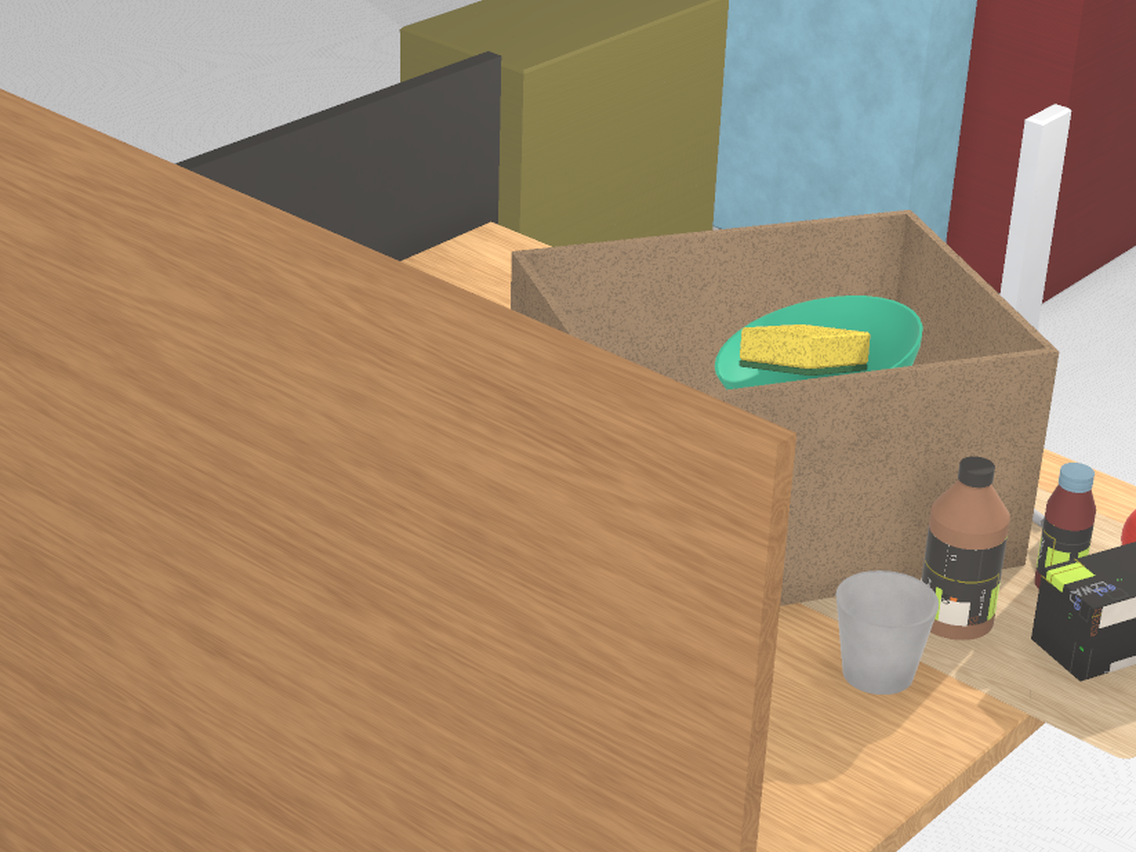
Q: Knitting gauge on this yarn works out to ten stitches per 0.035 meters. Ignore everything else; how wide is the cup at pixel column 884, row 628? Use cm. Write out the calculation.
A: Depth: about 191.4 cm
Edge pixels: (839, 632), (929, 632)
Apparent size = 929 - 839 = 90 px
Focal length: about 2340 px
Physical size = depth * apparent size / focal length = 191.4 * 90 / 2340 = 7.4 cm
